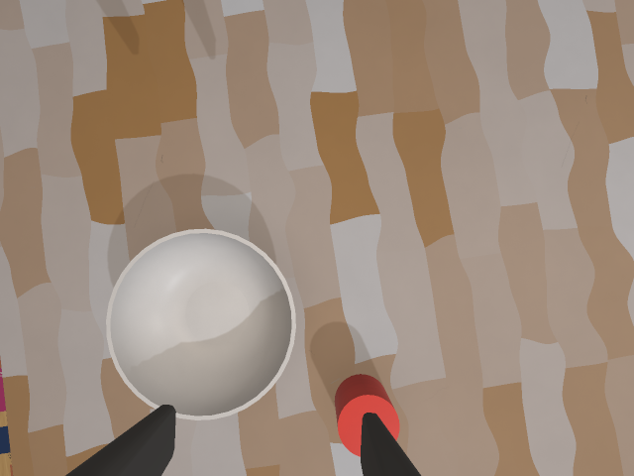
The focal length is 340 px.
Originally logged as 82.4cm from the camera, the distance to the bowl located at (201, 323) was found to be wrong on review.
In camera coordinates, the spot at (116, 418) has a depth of 28cm.
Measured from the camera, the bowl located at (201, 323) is 27.9cm away.
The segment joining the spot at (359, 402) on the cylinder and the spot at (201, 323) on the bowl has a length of 13.7cm.
